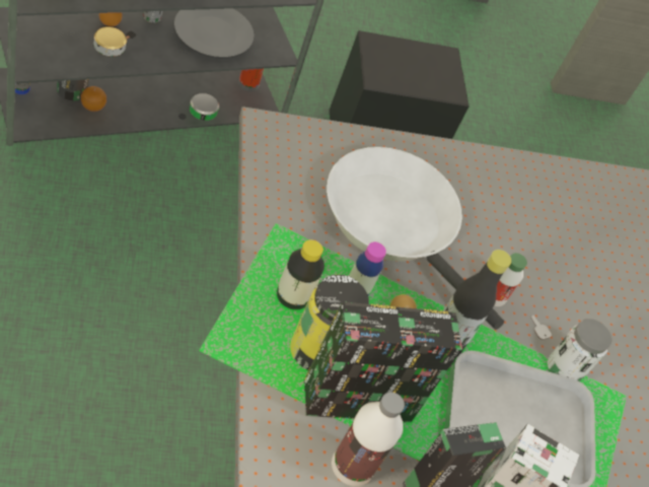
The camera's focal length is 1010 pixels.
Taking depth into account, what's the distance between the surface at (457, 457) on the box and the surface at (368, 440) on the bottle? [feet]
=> 0.4 feet
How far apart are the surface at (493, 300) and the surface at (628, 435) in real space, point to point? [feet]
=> 1.1 feet
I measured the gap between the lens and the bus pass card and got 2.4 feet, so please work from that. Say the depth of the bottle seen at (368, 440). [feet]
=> 4.3 feet
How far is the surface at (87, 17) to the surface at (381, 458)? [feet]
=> 6.1 feet
